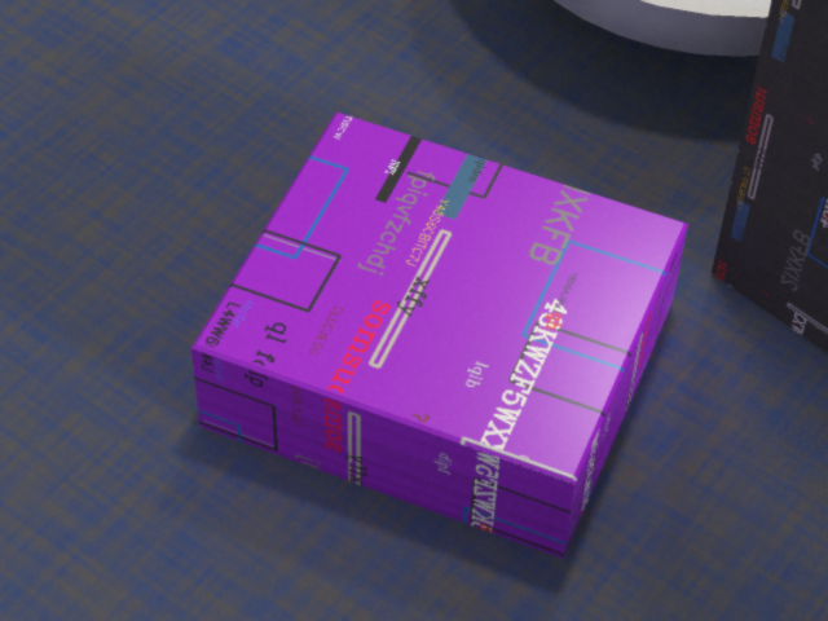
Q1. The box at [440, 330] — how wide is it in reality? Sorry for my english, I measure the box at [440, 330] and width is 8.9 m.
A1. It looks closer to 8.9 cm, so I'd double-check that 8.9 m.

